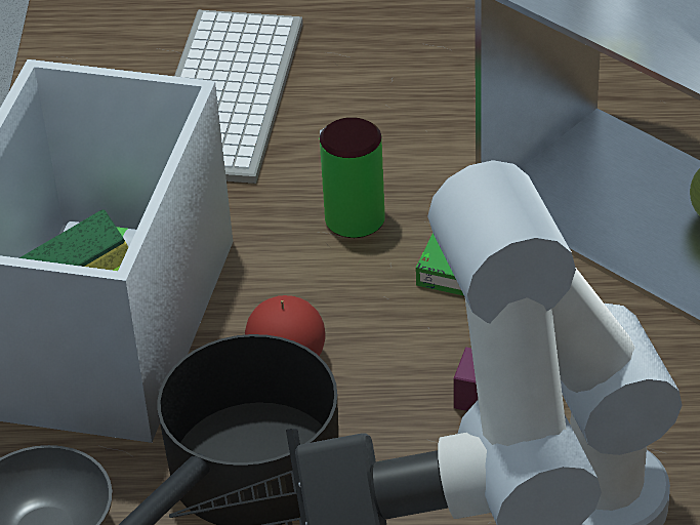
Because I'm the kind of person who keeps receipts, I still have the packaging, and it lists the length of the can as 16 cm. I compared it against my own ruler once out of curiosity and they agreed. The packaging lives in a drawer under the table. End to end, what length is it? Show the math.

Real size = 16.0 cm (your figure)
Answer: 16.0 cm
